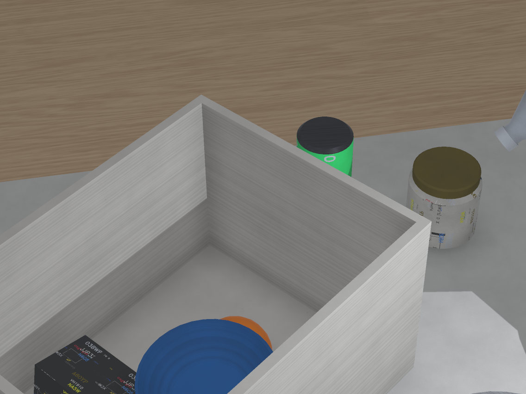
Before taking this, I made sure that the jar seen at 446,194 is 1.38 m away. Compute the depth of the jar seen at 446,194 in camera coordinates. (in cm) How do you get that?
Depth ≈ 138.0 cm (from the question)
So the depth is 138.0 cm.
